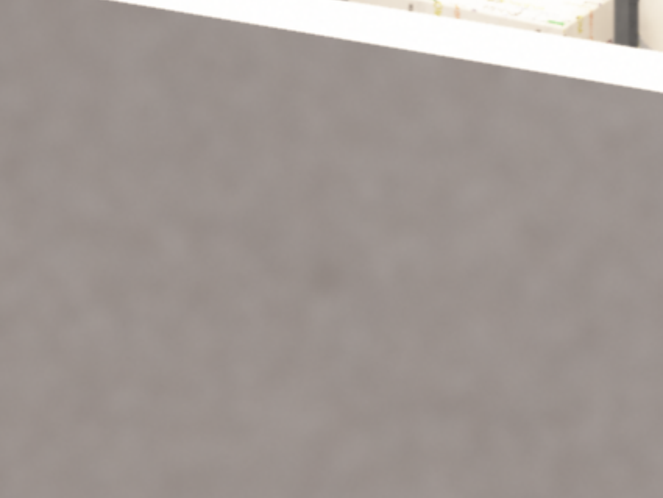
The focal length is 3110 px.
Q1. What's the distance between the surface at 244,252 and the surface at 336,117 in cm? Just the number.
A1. 4.5

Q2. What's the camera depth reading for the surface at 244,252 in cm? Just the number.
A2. 71.7

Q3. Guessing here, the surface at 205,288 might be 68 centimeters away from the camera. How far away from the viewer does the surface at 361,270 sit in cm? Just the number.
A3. 70.3

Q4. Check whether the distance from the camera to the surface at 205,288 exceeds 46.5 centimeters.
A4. yes

